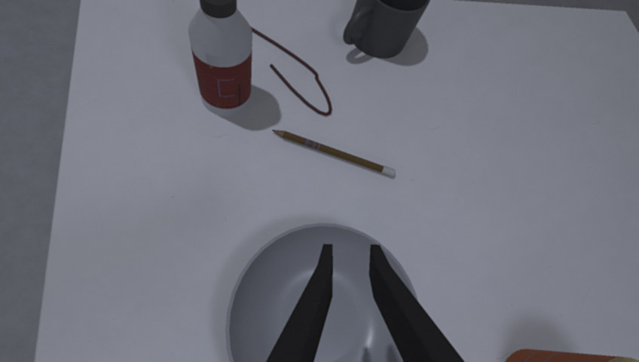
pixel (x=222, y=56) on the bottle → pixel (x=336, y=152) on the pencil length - 6.2 inches
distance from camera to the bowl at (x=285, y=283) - 13.1 inches
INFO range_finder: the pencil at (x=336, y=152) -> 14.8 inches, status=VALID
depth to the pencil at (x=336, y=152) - 14.8 inches
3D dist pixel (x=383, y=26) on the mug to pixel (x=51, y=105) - 49.6 inches
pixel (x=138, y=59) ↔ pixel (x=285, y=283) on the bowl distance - 11.4 inches
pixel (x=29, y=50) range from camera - 49 inches
